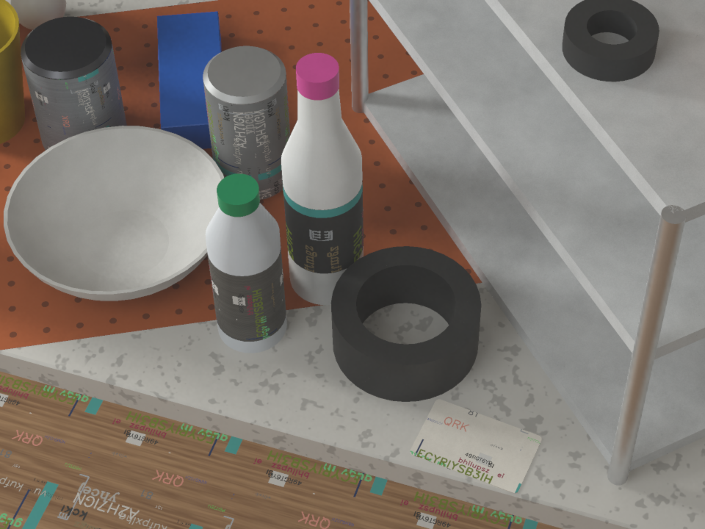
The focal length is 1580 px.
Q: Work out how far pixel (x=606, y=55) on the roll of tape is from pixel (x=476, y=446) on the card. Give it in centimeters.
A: 33.1 cm
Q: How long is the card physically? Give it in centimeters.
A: 8.5 cm
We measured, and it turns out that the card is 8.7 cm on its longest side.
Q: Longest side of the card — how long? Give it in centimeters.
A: 8.7 cm
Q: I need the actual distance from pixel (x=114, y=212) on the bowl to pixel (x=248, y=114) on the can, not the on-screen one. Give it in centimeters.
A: 16 cm
